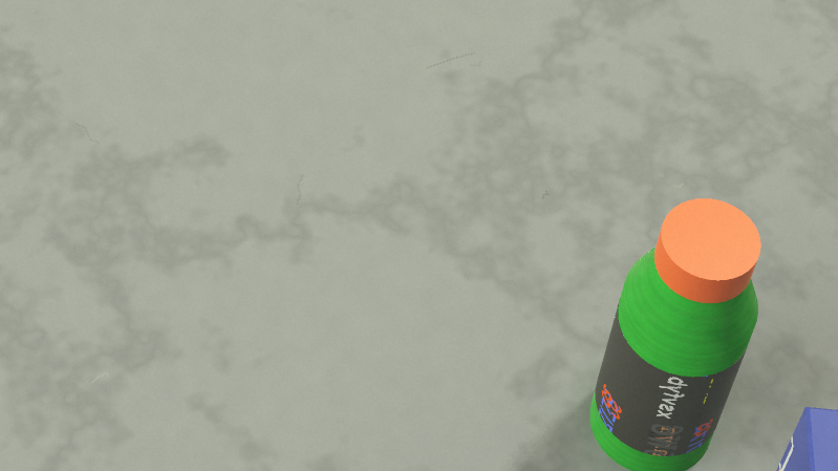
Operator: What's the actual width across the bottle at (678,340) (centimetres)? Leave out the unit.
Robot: 4.1
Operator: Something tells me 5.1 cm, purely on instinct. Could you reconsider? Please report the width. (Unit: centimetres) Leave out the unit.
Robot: 4.1
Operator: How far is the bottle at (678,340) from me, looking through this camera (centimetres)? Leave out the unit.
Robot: 59.8
